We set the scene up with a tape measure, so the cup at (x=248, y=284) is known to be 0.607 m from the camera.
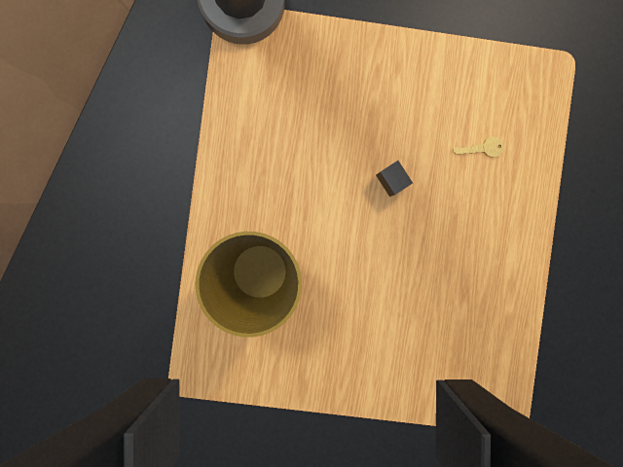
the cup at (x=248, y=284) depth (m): 0.607
